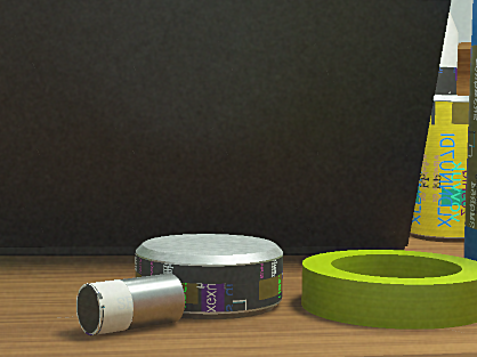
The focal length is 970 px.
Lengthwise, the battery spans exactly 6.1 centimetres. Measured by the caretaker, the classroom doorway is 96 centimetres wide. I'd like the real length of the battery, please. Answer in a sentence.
The true length of the battery, not its pixel size, is 6.1 centimetres.
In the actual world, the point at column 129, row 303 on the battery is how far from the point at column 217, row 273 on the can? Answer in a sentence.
A string stretched from the point at column 129, row 303 on the battery to the point at column 217, row 273 on the can would measure 6 centimetres.
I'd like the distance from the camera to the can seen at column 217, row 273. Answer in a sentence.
Along the camera's viewing axis, the can seen at column 217, row 273 is 57.6 centimetres out.
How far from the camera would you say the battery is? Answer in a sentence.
The range from the camera to the battery is 54 centimetres.
